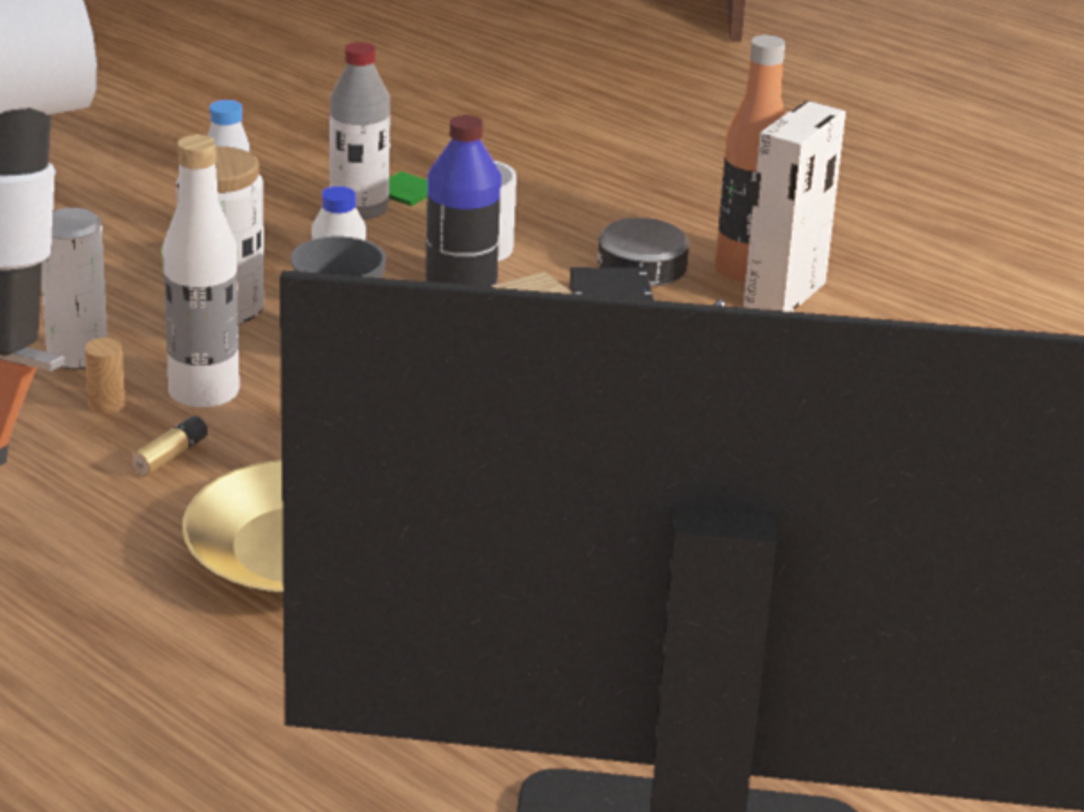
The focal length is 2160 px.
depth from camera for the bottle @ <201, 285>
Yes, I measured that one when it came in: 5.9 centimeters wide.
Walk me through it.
Physical span = 5.9 cm, as given
Edges: (163, 271), (235, 269)
Span in the image = √((235 - 163)² + (271 - 269)²) = 72 px
Depth = focal length · physical span / span in the image = 2160 · 5.9 / 72 = 177.0 cm
